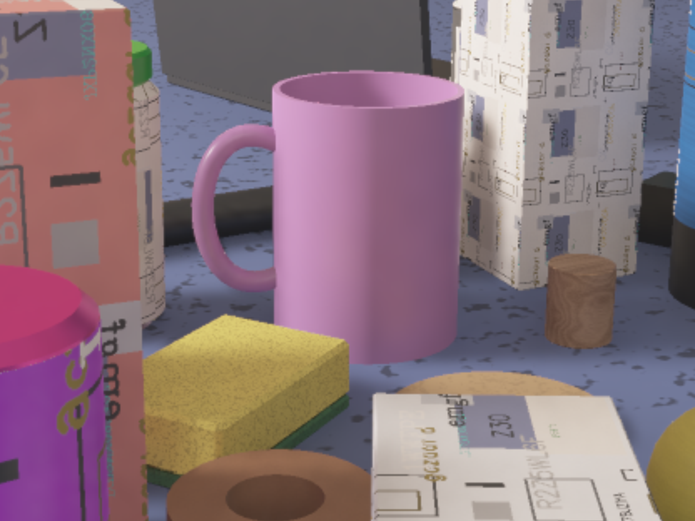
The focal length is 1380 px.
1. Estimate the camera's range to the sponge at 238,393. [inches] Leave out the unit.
19.7
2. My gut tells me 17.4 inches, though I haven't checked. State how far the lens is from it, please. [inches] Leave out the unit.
19.7
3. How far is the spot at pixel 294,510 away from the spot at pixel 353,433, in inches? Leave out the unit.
3
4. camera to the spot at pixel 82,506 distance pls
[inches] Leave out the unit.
12.5
